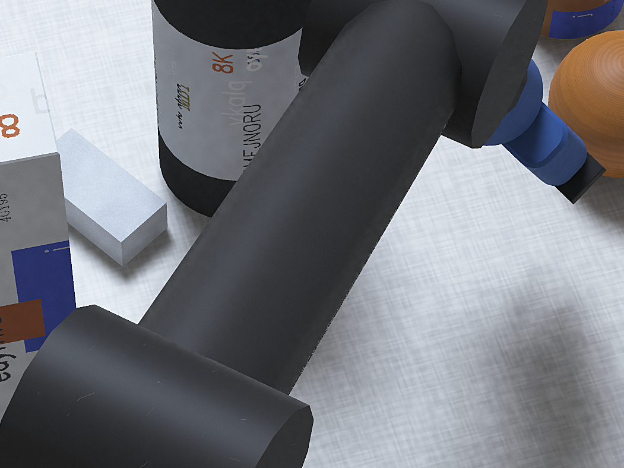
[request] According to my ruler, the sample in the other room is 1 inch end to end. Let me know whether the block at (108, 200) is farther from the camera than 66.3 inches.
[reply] no
